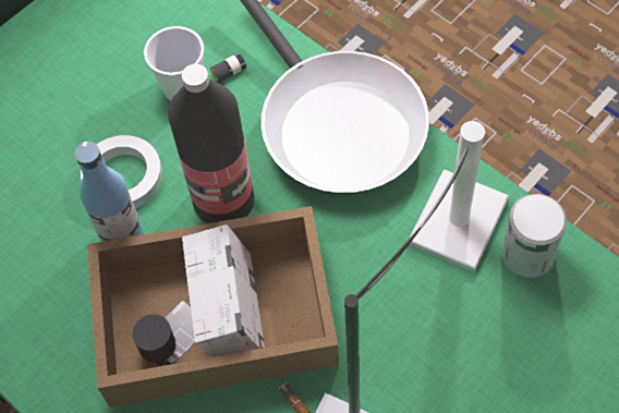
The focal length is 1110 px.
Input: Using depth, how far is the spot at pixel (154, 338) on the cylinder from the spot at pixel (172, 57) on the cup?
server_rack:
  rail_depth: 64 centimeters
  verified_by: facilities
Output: roughly 45 centimeters
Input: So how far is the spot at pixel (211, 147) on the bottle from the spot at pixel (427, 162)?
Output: roughly 37 centimeters
